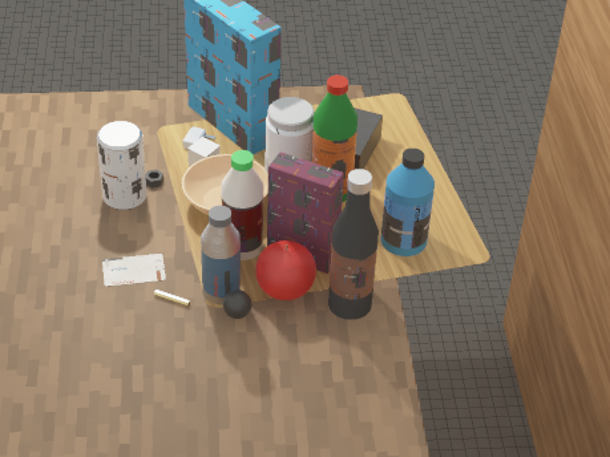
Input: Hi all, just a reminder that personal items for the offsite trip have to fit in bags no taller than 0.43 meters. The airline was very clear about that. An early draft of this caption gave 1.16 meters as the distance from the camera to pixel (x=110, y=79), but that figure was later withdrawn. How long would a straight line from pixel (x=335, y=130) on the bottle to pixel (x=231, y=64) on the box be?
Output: 0.21 meters.
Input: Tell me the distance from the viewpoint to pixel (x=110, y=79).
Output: 3.15 meters.
